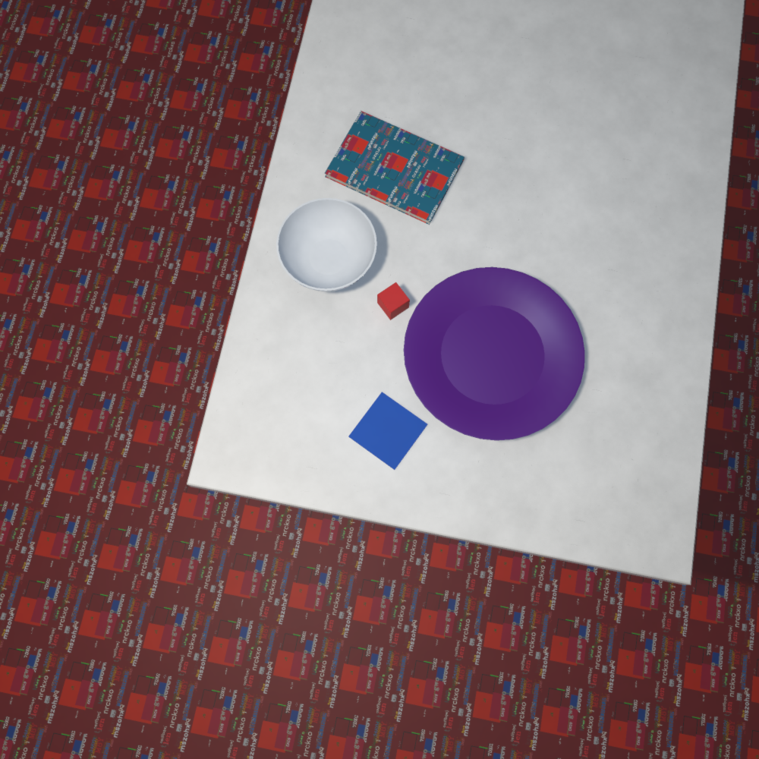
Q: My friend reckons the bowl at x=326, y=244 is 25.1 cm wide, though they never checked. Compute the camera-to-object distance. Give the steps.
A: Real size: about 15.0 cm
Edges: (276, 244), (376, 244)
Apparent size = 376 - 276 = 100 px
Focal length: about 800 px
Depth = focal length * real size / apparent size = 800 * 15.0 / 100 = 120.0 cm
